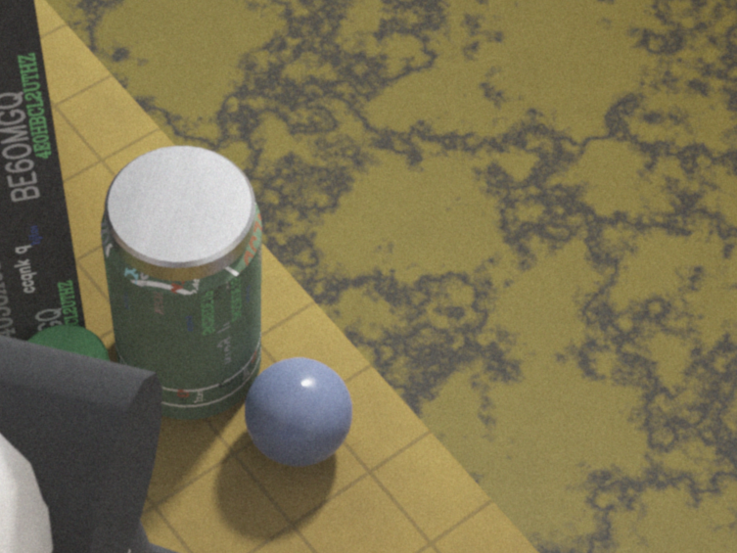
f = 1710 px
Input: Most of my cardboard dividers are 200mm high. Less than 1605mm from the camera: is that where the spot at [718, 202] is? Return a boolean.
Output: False
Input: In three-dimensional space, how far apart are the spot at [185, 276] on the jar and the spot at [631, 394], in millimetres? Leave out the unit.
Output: 1033
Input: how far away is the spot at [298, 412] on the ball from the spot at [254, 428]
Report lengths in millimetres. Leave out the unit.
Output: 27
